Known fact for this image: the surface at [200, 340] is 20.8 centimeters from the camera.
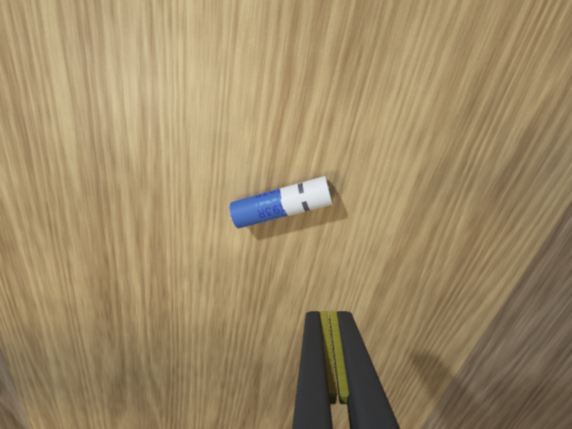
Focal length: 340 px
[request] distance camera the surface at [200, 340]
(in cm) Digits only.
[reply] 20.8
